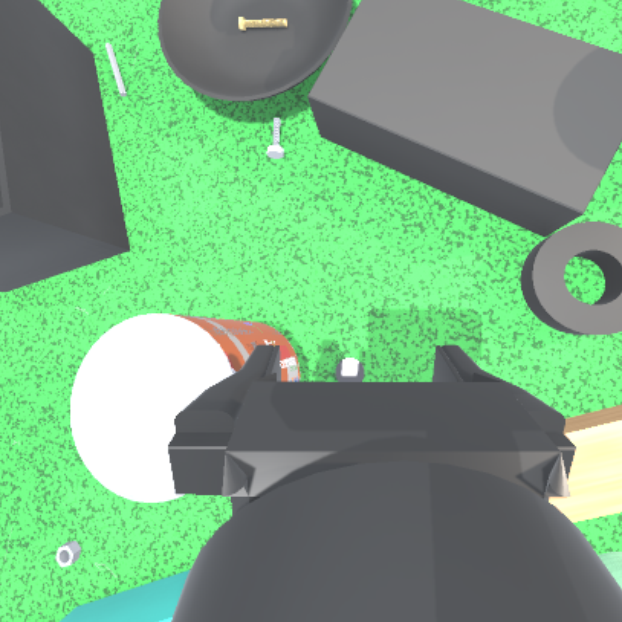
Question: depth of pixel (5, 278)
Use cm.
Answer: 27.4 centimeters

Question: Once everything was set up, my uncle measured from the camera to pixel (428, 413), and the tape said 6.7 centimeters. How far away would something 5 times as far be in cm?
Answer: 33.5 centimeters

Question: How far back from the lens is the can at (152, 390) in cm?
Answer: 14.5 centimeters

